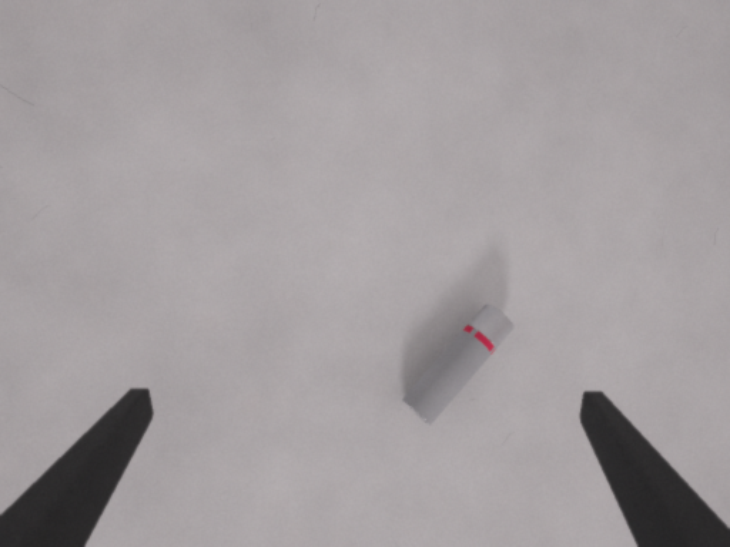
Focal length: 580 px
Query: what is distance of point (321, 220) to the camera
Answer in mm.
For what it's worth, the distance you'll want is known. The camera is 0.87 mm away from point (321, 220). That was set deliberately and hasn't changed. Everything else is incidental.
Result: About 223 mm, going by the photo. Is 0.87 mm a typo?
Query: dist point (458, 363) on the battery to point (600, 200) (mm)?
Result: 97 mm
